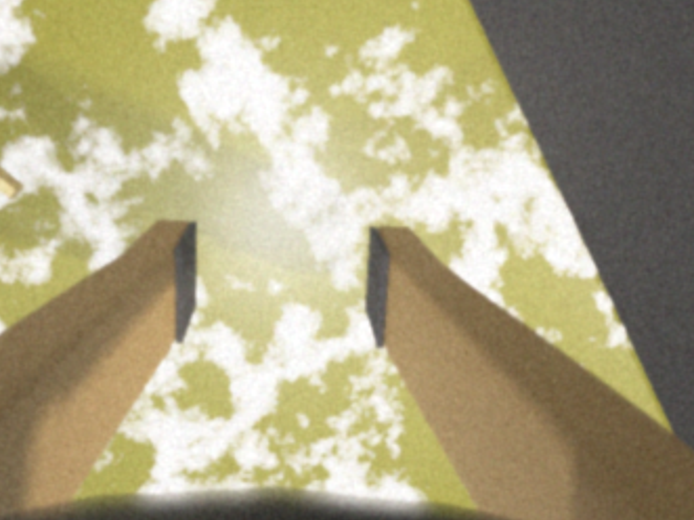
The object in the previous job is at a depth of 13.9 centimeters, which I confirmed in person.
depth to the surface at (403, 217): 15.6 centimeters.
